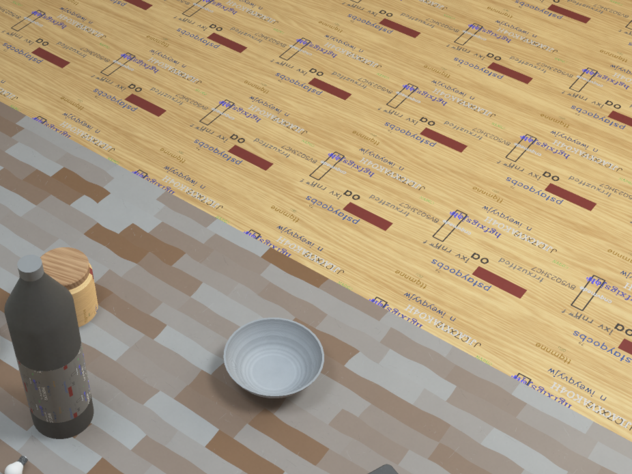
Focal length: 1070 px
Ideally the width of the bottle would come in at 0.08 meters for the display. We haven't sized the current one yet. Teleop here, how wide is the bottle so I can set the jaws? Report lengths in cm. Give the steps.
Distance ≈ 137.8 cm
Opposite edges: (15, 353), (81, 340)
Size in pixels = sqrt((81 - 15)^2 + (353 - 340)^2) = 67 px
Actual size = distance * size in pixels / focal length = 137.8 * 67 / 1070 = 8.6 cm
